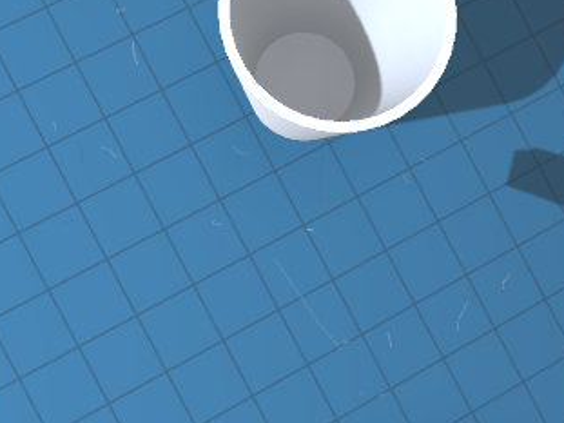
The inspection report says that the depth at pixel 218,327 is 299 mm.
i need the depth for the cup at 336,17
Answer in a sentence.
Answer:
The z-distance from the camera to the cup at 336,17 is 280 mm.
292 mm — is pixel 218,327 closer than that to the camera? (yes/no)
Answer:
no
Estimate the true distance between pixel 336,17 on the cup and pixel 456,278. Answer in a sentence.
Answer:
Pixel 336,17 on the cup and pixel 456,278 are 125 mm apart.
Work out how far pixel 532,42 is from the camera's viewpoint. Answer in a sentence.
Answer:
The range from the camera to pixel 532,42 is 313 mm.
